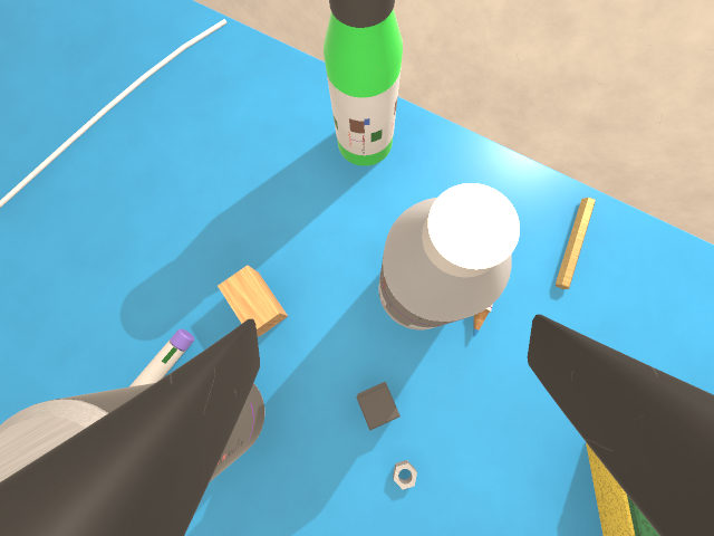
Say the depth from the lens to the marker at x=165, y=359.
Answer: 22.4 cm
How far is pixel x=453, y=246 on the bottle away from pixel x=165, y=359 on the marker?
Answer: 20.1 cm
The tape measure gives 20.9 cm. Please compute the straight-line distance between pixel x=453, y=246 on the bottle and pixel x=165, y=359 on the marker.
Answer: 20.9 cm
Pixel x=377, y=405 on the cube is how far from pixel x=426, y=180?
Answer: 16.7 cm
